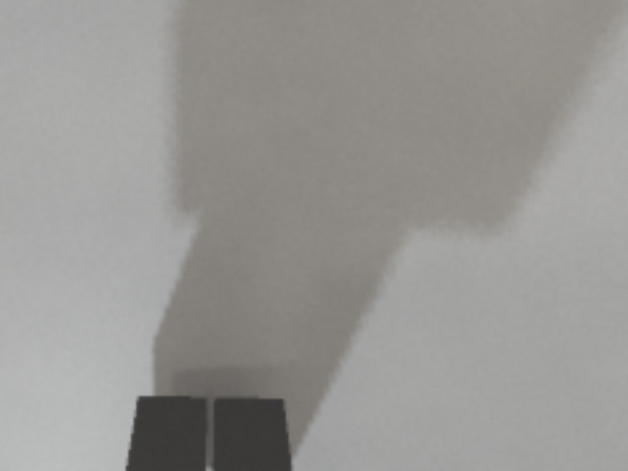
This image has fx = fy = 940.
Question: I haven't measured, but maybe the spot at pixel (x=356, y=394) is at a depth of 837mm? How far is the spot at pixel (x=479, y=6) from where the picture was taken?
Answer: ~114mm.

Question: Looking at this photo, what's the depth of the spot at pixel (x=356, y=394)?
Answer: ~131mm.

